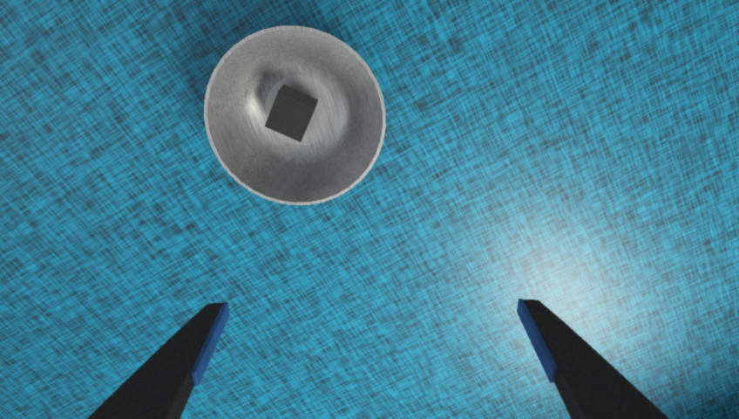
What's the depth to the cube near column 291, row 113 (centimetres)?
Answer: Somewhere near 44.2 cm.
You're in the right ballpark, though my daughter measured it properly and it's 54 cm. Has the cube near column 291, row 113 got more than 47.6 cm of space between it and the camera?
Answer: yes
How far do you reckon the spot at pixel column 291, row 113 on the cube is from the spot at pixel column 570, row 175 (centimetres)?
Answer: Straight line: 35.6 cm.
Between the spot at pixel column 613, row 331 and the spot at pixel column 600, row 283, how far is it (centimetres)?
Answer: 8.9 cm
